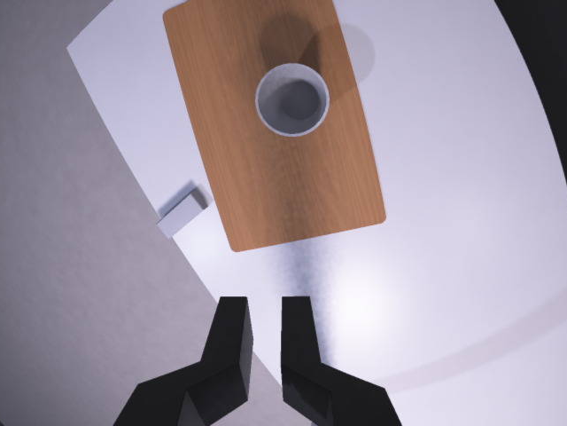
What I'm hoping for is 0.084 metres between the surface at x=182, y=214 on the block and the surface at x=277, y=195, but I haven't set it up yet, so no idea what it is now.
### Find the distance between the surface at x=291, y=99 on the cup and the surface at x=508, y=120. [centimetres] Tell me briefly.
My estimate is 30.7cm.

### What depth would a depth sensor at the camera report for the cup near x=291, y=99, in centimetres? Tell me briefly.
Its depth is about 43.1cm.

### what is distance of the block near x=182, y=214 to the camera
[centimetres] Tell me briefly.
Roughly 49.1cm from the viewpoint.

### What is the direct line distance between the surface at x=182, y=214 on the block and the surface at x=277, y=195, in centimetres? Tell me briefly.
It comes to 14.5cm.

